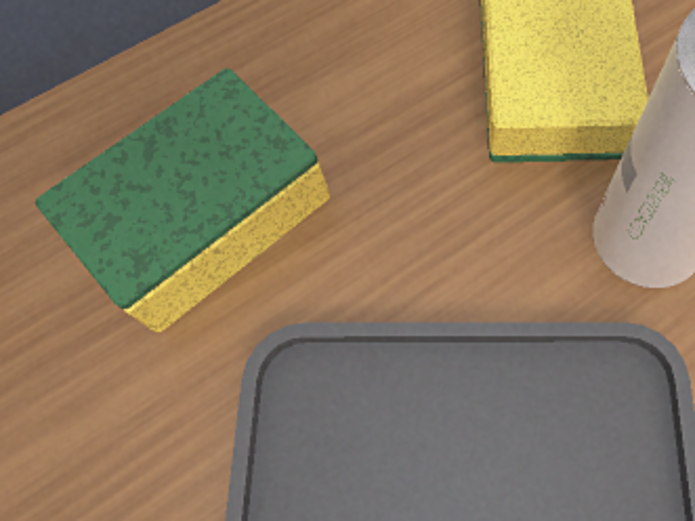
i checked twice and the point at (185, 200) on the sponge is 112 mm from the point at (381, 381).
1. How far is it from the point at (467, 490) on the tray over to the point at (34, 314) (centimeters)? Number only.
20.9
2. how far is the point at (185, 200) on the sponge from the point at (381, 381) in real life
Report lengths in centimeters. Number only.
11.2
